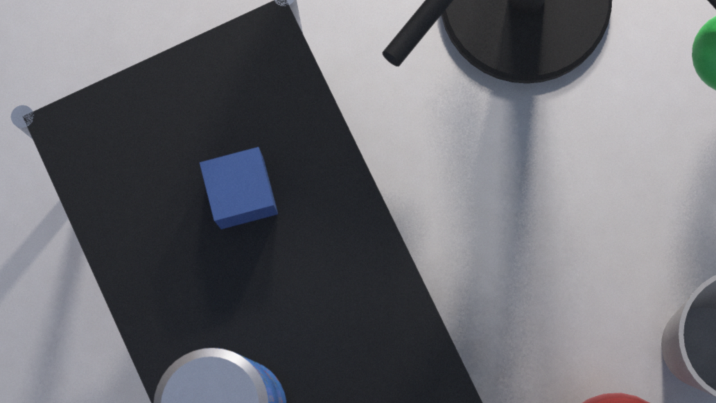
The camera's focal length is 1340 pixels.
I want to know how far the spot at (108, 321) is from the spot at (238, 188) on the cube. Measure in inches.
10 in
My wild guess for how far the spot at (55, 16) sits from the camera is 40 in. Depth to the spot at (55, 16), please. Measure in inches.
39 in
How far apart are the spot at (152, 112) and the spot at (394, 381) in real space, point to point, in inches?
8 in
